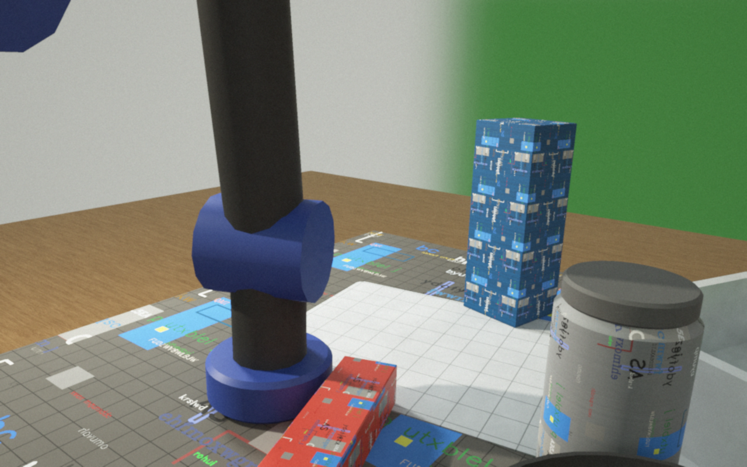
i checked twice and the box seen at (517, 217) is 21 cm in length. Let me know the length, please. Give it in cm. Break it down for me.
True span ≈ 21.0 cm (your figure)
There's nothing to calculate: the length is 21.0 cm.
